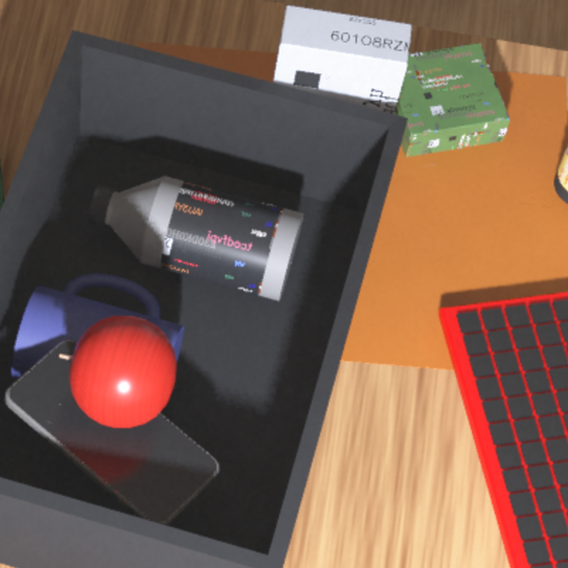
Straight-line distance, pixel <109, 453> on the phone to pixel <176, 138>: 30 cm.
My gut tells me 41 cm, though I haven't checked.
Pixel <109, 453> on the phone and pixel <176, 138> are 30 cm apart.
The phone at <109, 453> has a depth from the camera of 132 cm.
